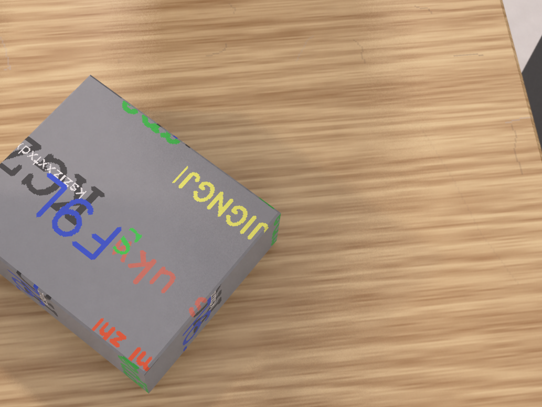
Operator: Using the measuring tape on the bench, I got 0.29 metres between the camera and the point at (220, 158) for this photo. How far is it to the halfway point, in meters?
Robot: That would be 0.145 metres.
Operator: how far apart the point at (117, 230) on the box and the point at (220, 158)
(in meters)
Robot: 0.046 metres
